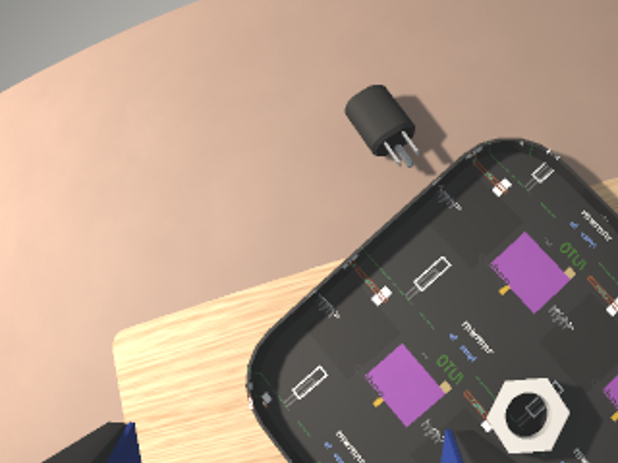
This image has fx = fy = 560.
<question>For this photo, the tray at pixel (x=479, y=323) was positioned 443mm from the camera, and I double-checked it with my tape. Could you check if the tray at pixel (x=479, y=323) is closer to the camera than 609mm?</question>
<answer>Yes.</answer>
